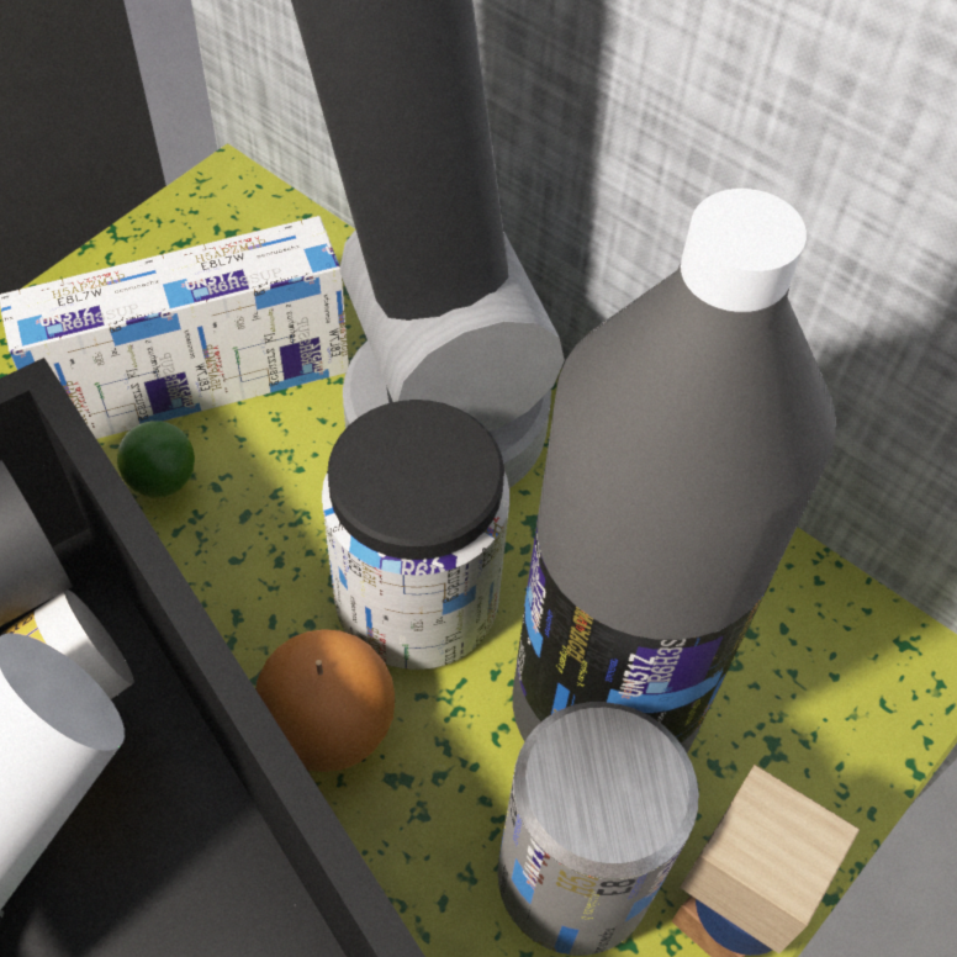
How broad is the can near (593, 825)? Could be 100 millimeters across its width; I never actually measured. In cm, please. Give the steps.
Distance ≈ 44.6 cm
Opposite edges: (507, 814), (684, 844)
Size in the image = √((684 - 507)² + (844 - 814)²) = 180 px
Focal length ≈ 1260 px
Actual size = distance × size in the image / focal length = 44.6 × 180 / 1260 = 6.4 cm
